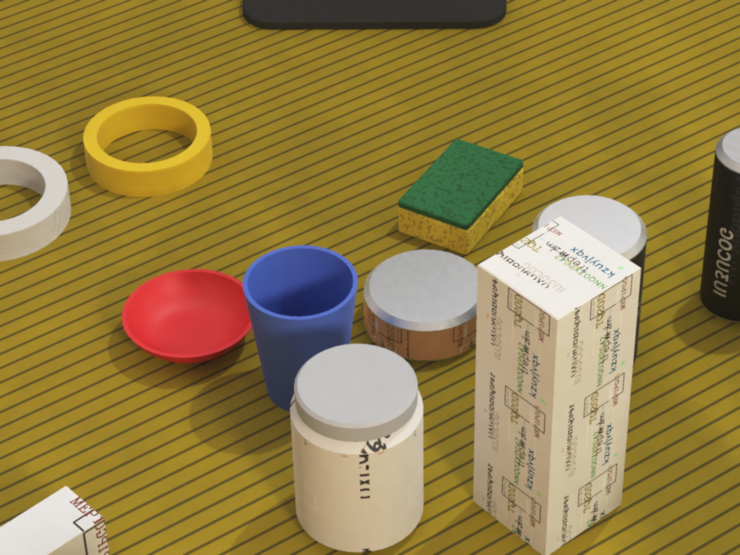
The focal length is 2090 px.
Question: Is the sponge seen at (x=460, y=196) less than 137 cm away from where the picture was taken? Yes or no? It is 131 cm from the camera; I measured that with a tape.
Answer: Yes.

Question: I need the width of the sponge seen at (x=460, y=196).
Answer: 6 cm wide.

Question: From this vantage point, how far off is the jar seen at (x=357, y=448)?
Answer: It's 106 cm away.

